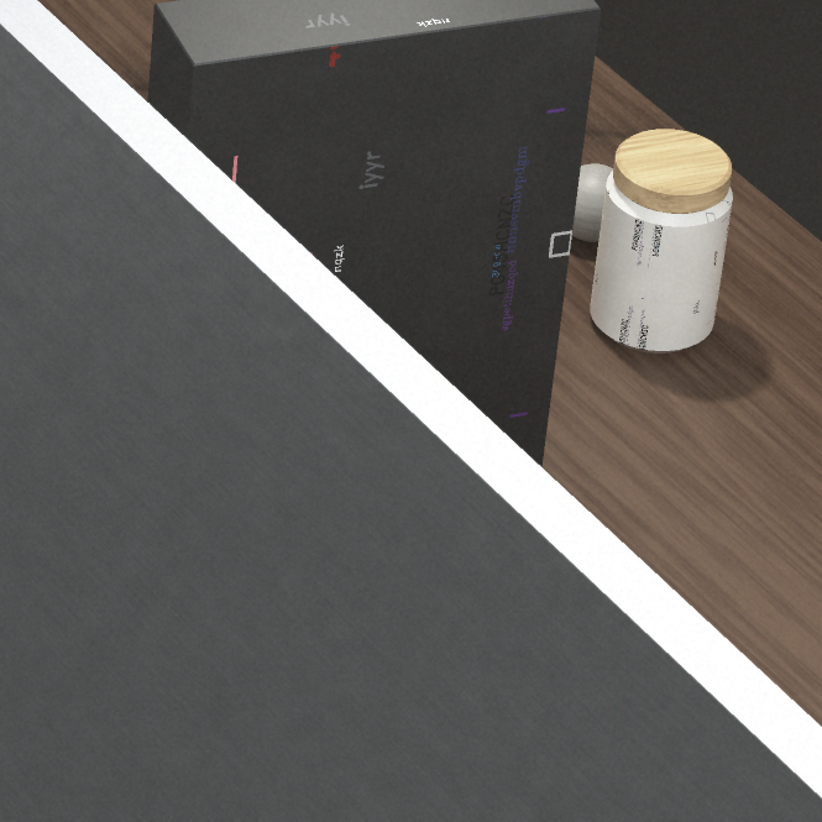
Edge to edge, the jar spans 0.07 metres.
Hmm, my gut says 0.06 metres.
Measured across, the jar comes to 0.07 metres.
